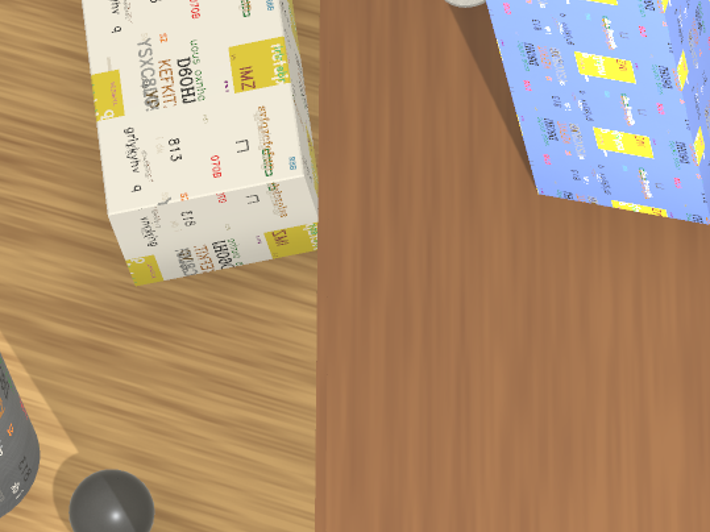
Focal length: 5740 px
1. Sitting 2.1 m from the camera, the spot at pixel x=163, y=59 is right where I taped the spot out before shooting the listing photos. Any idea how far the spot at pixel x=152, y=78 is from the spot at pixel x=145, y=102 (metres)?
approximately 0.01 m
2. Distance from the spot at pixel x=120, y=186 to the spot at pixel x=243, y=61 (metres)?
approximately 0.07 m
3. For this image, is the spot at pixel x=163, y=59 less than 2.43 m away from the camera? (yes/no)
yes
